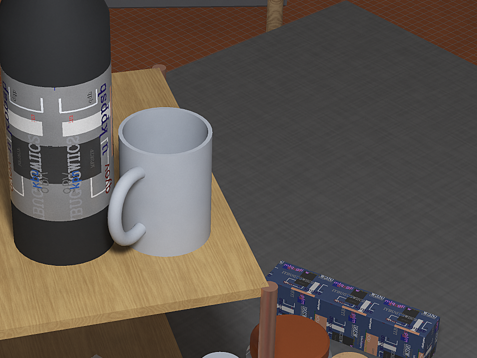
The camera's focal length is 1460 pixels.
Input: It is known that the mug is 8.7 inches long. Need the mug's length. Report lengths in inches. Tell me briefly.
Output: The true length of the mug, not its pixel size, is 8.7 inches.
